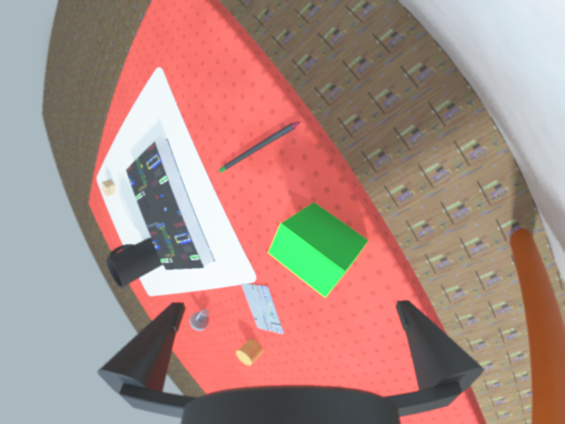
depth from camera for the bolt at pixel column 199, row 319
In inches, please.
19.3

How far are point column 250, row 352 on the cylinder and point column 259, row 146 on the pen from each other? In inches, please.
13.1

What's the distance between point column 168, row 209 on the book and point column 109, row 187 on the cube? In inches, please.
10.9

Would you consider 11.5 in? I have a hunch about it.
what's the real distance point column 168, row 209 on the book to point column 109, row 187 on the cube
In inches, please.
10.9

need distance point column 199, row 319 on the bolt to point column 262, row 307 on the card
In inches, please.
6.5

